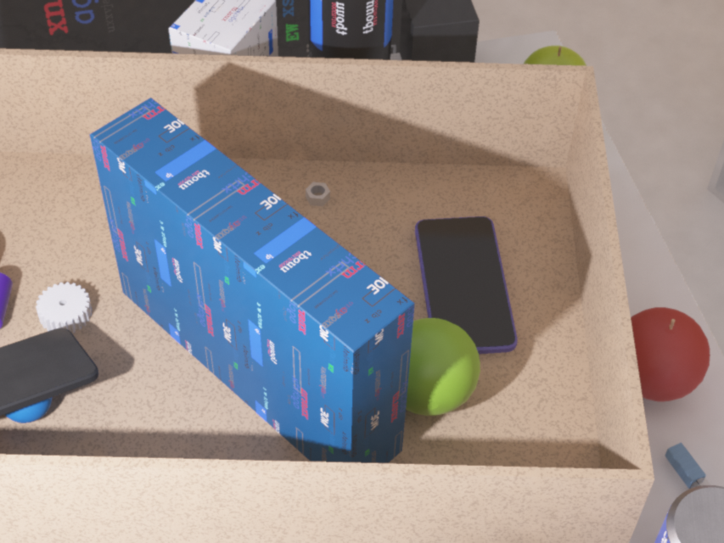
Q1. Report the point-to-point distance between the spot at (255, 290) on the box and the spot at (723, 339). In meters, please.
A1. 1.453

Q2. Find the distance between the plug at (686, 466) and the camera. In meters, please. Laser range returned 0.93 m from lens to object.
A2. 0.93

